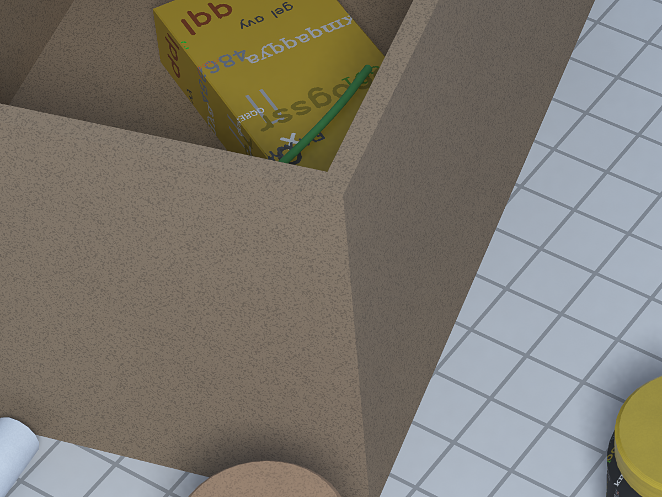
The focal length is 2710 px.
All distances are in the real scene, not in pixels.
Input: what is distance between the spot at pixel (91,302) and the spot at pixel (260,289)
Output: Approx. 9.4 cm
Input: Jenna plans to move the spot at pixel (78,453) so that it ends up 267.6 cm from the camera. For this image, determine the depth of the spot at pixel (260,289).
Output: Approx. 120.7 cm
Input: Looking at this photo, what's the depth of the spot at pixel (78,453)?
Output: Approx. 134.1 cm
